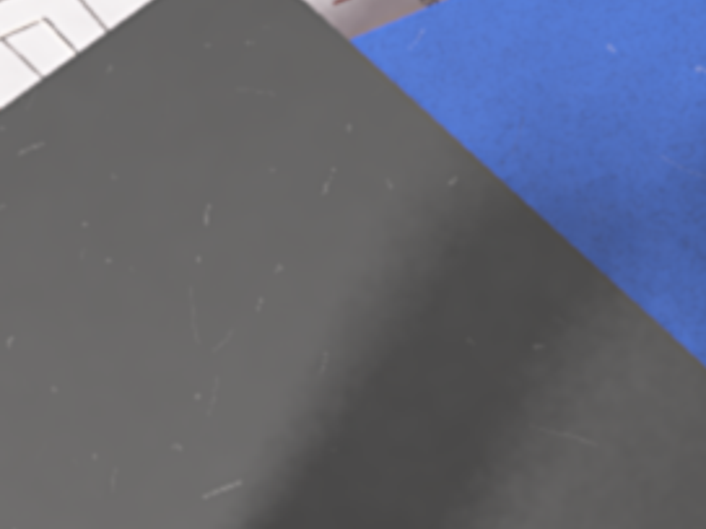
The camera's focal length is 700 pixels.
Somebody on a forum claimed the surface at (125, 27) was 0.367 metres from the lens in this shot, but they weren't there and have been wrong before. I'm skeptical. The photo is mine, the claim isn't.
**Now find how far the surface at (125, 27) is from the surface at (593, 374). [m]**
0.264

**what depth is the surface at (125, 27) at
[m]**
0.339

